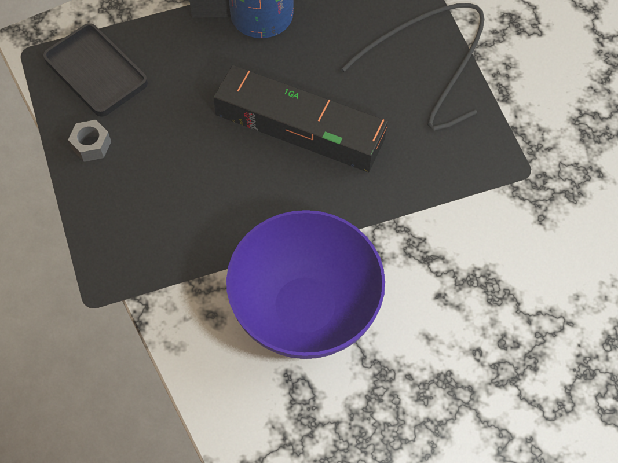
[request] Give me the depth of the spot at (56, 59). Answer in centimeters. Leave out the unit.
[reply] 112.6
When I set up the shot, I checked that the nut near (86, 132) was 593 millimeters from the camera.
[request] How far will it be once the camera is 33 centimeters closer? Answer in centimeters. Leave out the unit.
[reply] 26.3
